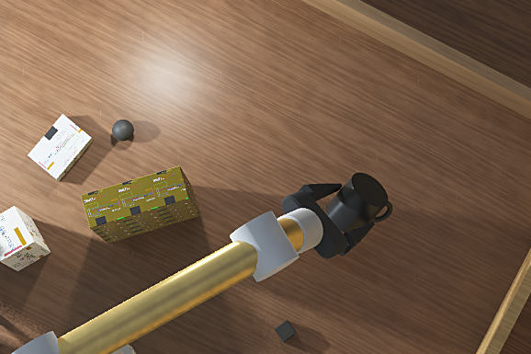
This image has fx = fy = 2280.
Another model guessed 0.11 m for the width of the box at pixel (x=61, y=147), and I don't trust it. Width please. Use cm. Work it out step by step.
Distance from the camera ≈ 414.3 cm
Opposite edges: (43, 167), (78, 126)
Size in pixels = √((78 − 43)² + (167 − 126)²) = 54 px
Actual size = distance from the camera × size in pixels ÷ focal length = 414.3 × 54 ÷ 2280 = 9.8 cm
